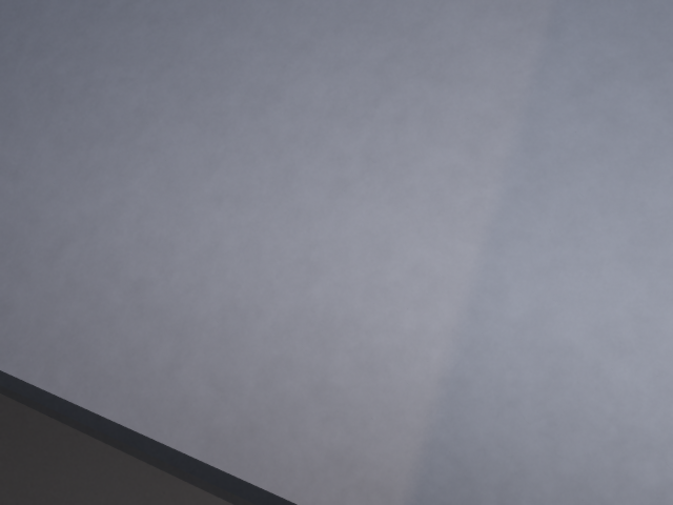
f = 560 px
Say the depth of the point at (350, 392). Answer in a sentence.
Seen from the camera, the point at (350, 392) lies at a depth of 107.7 centimetres.
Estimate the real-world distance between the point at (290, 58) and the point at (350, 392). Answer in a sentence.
Measured in 3D, the distance from the point at (290, 58) to the point at (350, 392) is 85.3 centimetres.
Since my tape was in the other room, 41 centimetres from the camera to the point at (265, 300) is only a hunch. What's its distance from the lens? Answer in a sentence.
Relative to the camera, the point at (265, 300) sits at a depth of 120.6 centimetres.
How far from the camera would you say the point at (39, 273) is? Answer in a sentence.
Seen from the camera, the point at (39, 273) lies at a depth of 143.5 centimetres.
